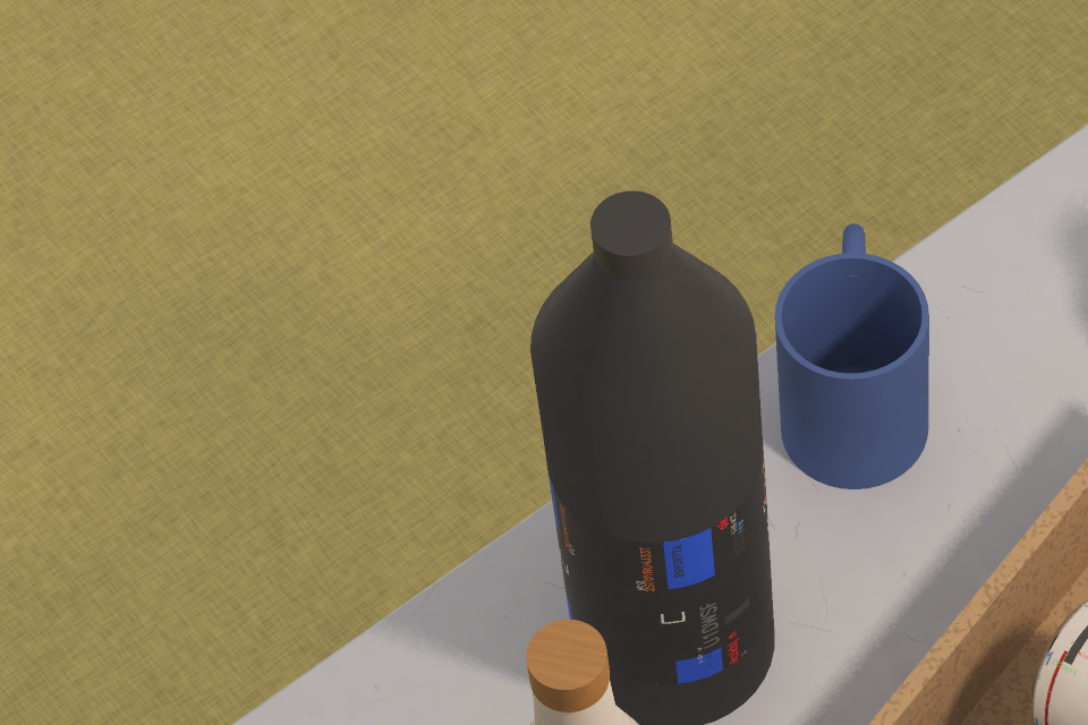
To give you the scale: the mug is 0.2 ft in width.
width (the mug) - 0.2 ft
